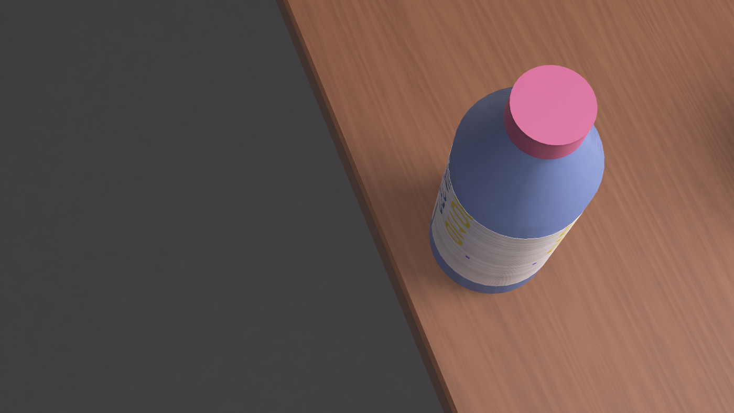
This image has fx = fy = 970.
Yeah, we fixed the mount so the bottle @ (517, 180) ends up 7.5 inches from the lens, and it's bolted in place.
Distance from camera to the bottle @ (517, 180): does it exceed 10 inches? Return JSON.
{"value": false}

